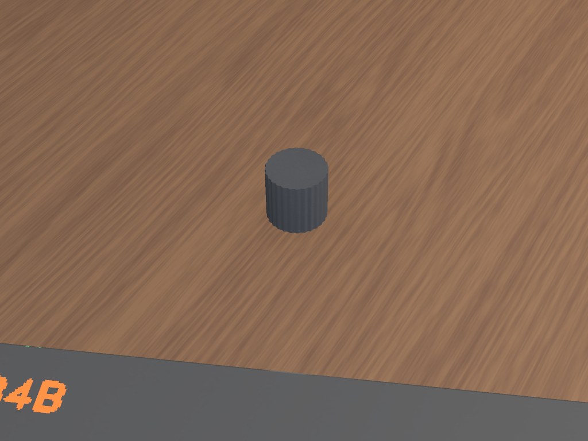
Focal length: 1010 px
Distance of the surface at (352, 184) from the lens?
The camera is 17.6in from the surface at (352, 184).
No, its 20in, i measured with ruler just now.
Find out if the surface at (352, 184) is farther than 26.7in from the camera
Nope
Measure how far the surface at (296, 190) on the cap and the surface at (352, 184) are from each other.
It comes to 2.1in.
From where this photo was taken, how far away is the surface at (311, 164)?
The depth is 18.7in.
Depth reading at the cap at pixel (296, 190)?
It's 18.2in away.
